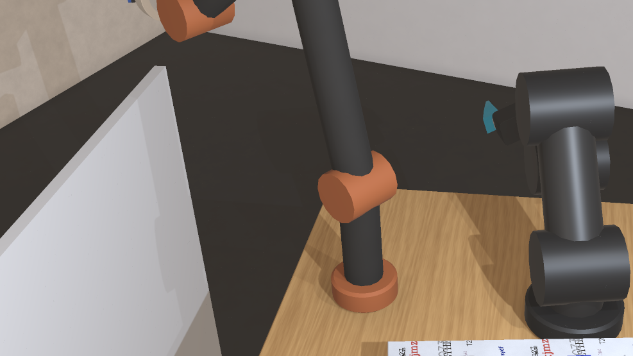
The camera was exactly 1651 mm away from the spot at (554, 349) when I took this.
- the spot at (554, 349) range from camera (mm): 1651
